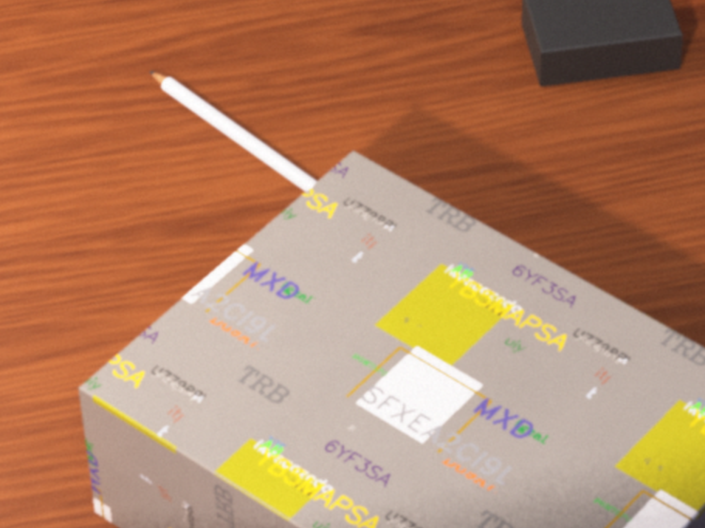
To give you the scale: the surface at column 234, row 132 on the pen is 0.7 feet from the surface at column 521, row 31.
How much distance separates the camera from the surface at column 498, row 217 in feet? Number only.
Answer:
6.3
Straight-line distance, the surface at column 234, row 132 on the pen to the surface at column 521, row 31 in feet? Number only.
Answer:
0.7
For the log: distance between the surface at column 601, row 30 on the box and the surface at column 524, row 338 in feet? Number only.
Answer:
1.2
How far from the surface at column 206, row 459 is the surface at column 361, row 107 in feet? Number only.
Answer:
1.4
